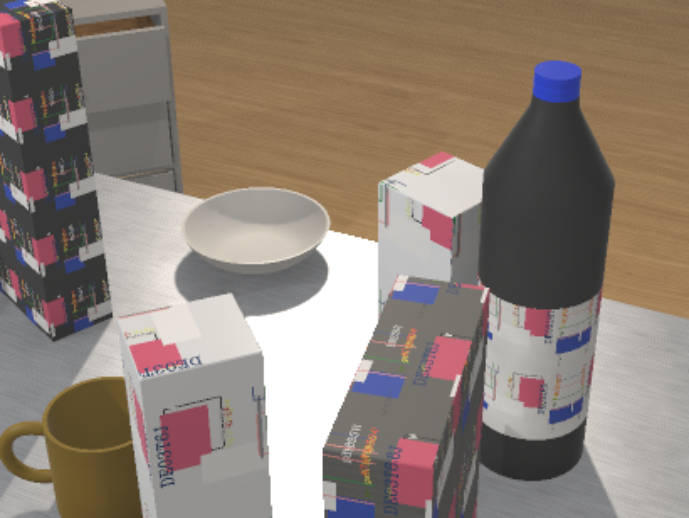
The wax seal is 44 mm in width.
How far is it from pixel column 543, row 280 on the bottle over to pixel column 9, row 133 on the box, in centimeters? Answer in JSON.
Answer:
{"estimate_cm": 44.1}
